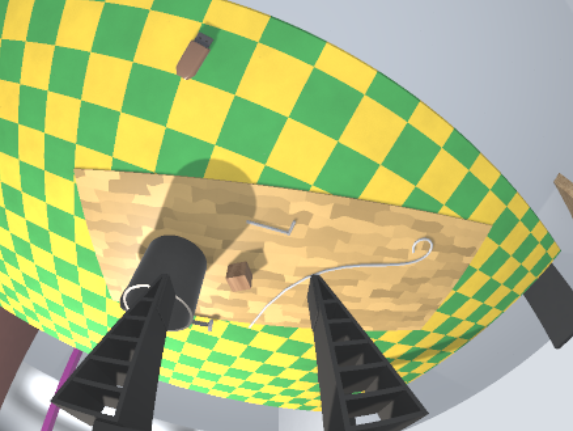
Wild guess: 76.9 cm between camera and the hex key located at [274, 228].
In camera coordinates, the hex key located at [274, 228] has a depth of 29 cm.
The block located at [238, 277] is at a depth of 29.9 cm.
